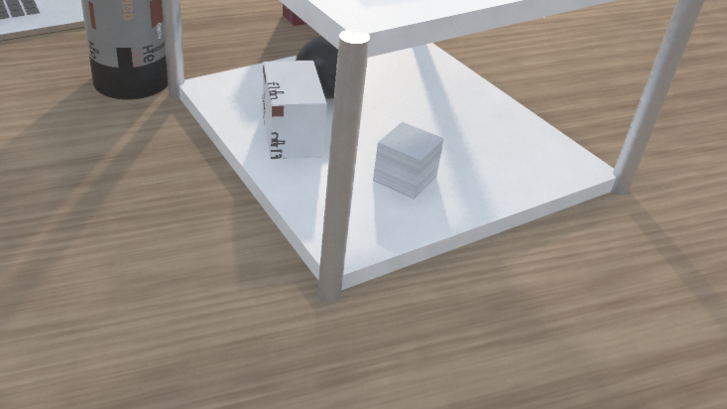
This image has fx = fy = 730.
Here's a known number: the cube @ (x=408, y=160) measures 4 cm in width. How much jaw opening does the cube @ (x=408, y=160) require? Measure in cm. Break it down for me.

Physical size ≈ 4.0 cm (given)
There's nothing to calculate: the width is 4.0 cm.
